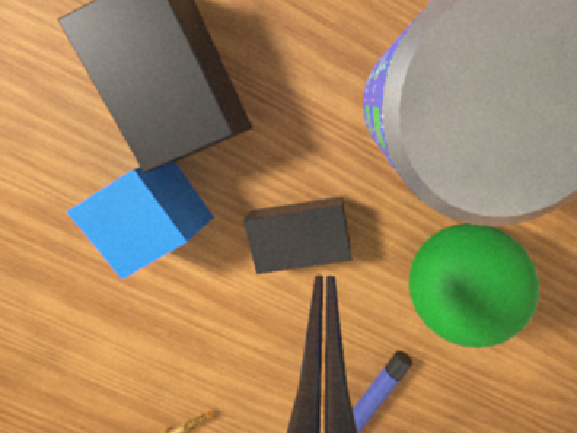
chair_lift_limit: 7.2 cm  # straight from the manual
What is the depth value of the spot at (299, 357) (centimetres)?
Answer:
26.6 cm
